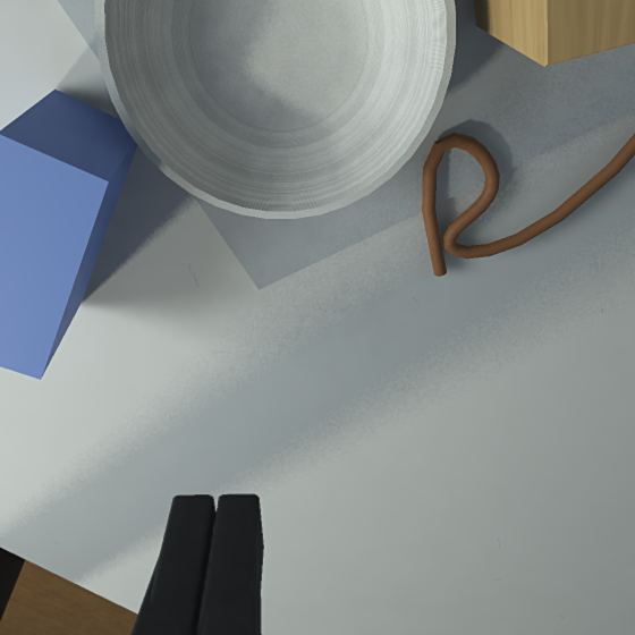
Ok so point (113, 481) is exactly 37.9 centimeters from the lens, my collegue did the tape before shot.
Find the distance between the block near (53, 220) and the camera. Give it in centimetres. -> Relative to the camera, the block near (53, 220) sits at a depth of 21.1 cm.
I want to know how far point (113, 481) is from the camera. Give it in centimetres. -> The camera sees point (113, 481) at a depth of 37.9 cm.
